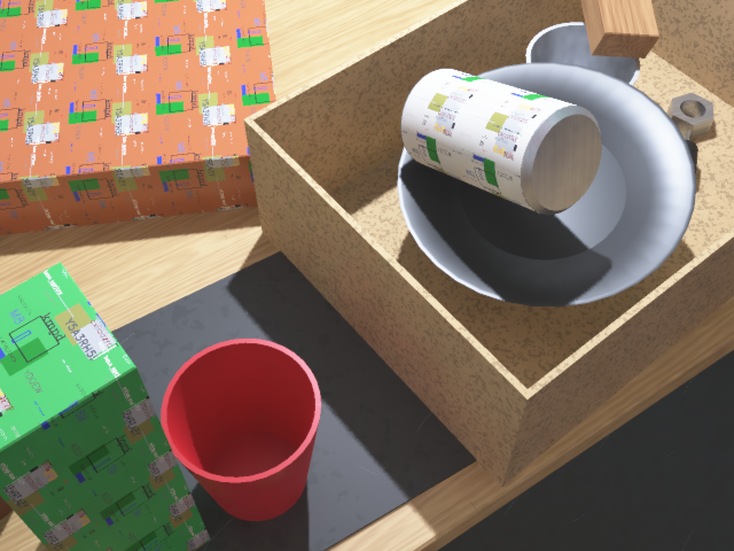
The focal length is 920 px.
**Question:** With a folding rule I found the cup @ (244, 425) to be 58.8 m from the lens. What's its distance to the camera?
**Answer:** I think there's been a mix-up: it looks like 58.8cm, not 58.8 m.

